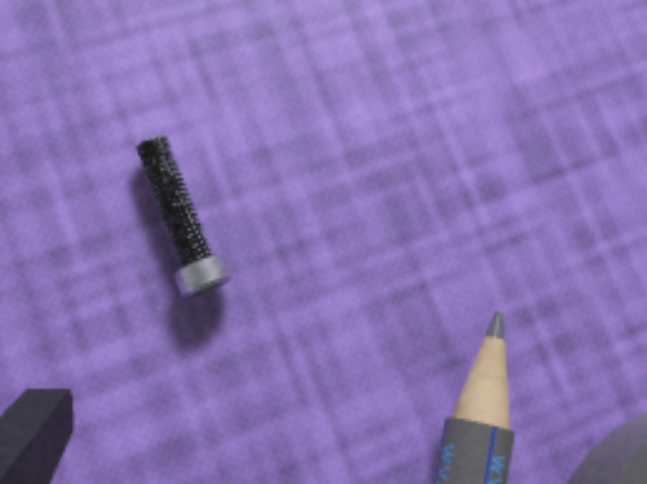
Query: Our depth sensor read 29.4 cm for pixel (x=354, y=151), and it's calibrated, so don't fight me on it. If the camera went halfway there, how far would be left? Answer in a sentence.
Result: That would be 14.7 cm.
